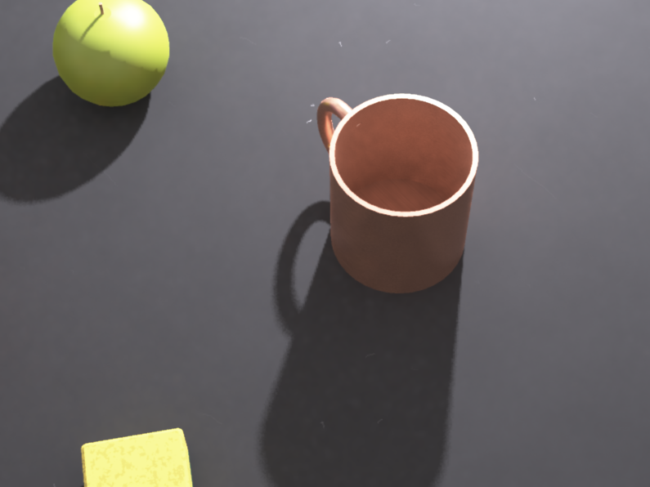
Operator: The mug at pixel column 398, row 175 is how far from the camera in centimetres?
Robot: About 87.7 cm.
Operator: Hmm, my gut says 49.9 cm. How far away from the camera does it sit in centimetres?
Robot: I'd say 87.7 cm.
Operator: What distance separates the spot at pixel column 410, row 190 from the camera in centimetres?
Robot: It's roughly 87.6 cm from the lens.
